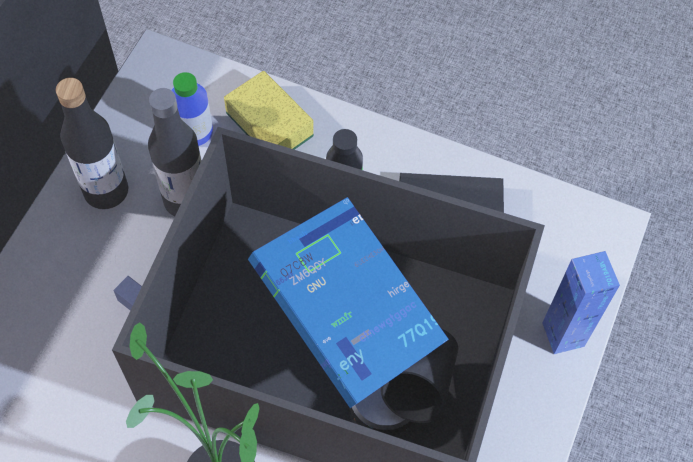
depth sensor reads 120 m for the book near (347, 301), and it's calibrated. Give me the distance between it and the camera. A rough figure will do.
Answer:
About 118 cm, going by the photo. Is 120 m a typo?
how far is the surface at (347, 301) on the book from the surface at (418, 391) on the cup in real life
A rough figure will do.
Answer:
Around 16 cm.
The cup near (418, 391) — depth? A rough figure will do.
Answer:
Roughly 126 cm.
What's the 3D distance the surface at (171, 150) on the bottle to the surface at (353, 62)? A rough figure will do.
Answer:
Roughly 138 cm in a straight line.
